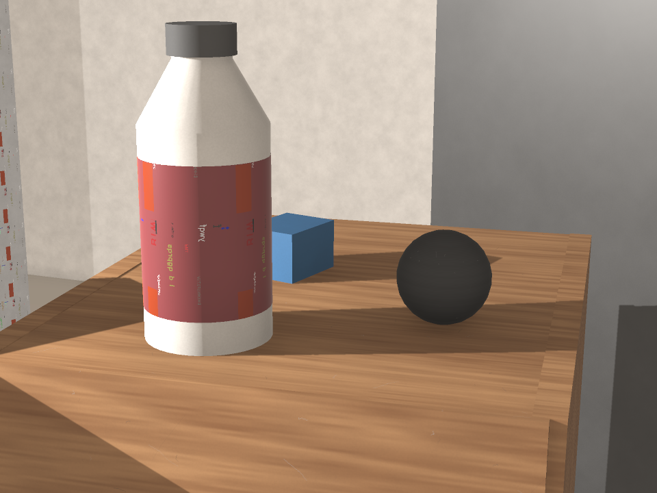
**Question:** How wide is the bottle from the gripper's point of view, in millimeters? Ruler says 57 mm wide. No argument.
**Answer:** According to the information above, 57 mm.

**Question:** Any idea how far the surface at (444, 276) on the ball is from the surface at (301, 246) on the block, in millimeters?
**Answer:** Straight line: 112 mm.

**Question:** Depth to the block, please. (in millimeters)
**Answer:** The depth is 572 mm.

